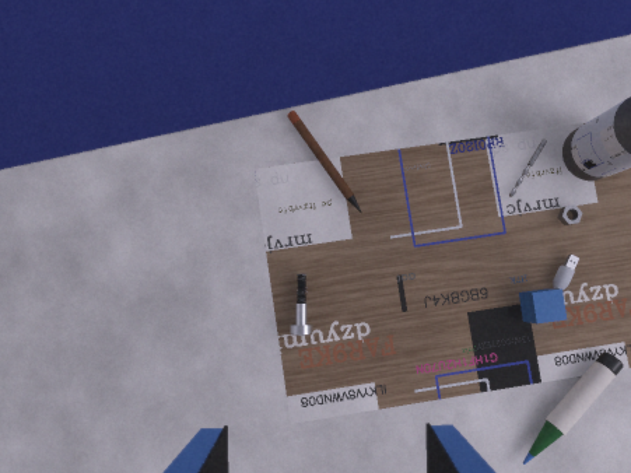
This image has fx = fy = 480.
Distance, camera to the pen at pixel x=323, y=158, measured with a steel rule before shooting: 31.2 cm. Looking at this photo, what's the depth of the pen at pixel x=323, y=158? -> 31.2 cm
